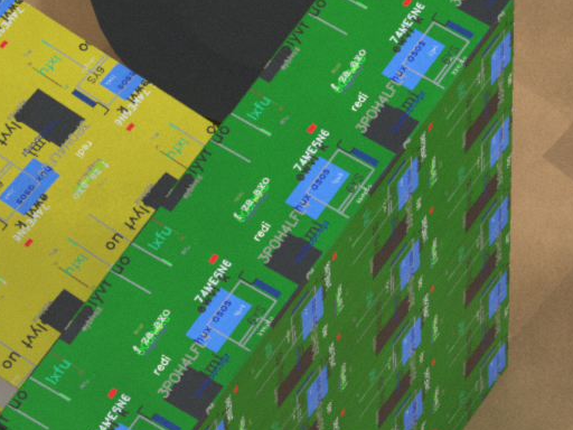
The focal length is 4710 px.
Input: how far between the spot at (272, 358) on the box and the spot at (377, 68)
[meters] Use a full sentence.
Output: Between the spot at (272, 358) on the box and the spot at (377, 68), the distance is 0.1 m.
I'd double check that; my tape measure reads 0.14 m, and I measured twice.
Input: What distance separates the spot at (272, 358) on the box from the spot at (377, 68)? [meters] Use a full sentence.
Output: Measured point to point, the spot at (272, 358) on the box and the spot at (377, 68) are 0.14 m apart.
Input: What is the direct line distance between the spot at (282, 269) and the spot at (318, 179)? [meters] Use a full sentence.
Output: Measured in 3D, the distance from the spot at (282, 269) to the spot at (318, 179) is 0.05 m.
